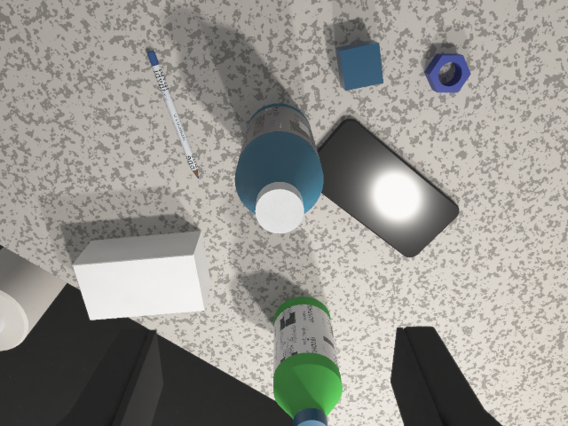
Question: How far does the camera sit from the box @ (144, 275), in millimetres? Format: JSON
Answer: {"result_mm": 450}

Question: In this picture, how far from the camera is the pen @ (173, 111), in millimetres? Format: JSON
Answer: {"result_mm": 430}

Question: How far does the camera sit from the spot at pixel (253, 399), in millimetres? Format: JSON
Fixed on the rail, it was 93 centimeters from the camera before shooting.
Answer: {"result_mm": 930}

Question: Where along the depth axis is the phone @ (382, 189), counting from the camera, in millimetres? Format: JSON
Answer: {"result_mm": 466}

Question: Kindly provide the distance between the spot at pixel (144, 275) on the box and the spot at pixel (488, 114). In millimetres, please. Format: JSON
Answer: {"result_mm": 368}

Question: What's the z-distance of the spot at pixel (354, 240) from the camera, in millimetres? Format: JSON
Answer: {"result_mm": 498}

